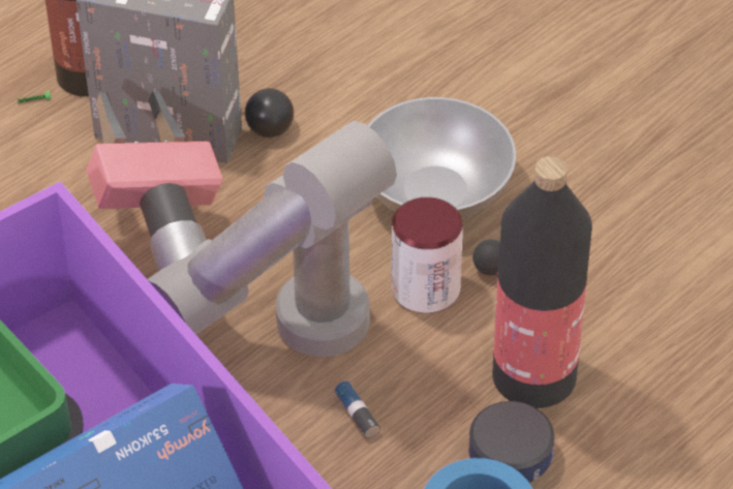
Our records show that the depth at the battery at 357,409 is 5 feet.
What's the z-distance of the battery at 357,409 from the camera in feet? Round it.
The range from the camera to the battery at 357,409 is 5 feet.
